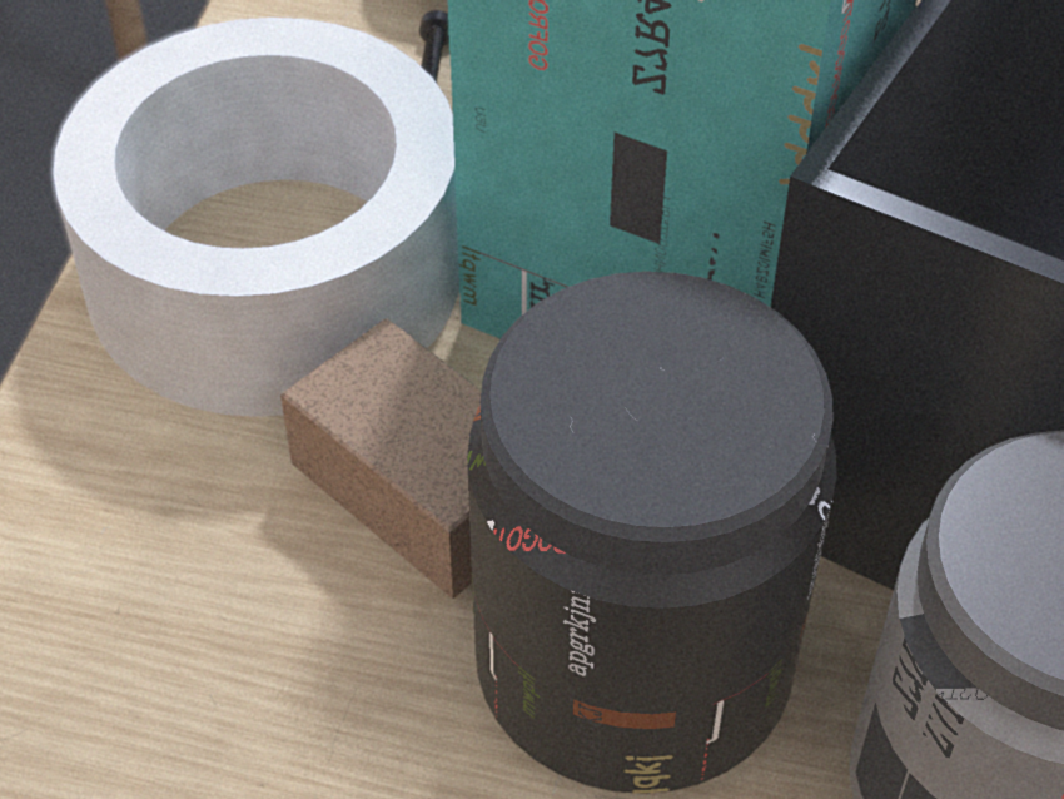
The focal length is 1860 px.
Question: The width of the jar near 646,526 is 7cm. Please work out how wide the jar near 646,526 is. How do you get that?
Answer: Physical size = 7.0 cm (given)
Answer: 7.0 cm
